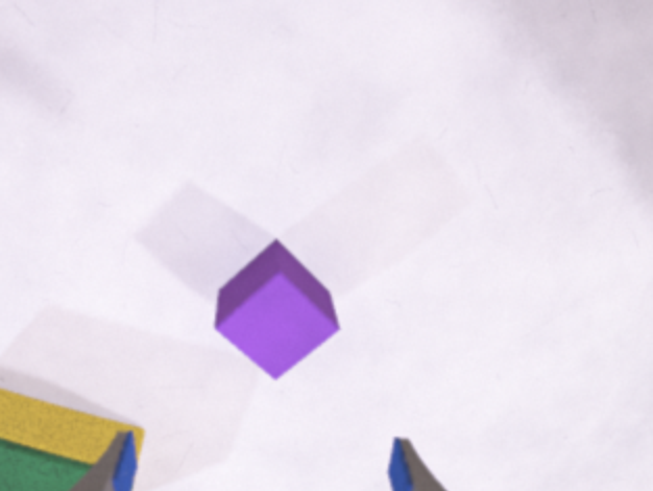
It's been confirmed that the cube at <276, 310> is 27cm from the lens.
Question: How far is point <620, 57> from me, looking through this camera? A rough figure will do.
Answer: 29cm.

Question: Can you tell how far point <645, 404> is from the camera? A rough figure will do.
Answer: 40cm.

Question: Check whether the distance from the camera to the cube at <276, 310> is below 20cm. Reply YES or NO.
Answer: NO.

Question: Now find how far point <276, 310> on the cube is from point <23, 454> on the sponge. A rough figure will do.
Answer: 18cm.

